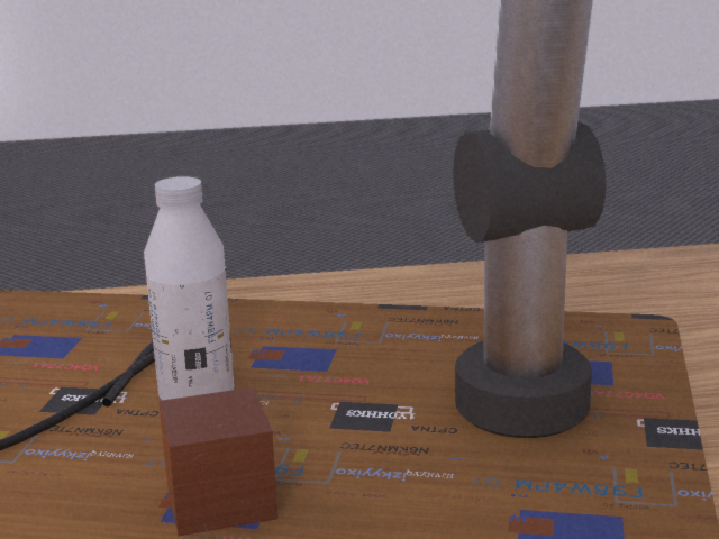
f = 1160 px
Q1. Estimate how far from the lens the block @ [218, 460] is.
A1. 0.635 m

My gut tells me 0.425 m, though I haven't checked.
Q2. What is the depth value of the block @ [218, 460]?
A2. 0.635 m

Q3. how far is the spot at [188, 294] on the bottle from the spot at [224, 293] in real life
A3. 0.029 m

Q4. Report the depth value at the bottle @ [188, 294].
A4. 0.76 m

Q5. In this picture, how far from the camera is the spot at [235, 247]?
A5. 3.741 m

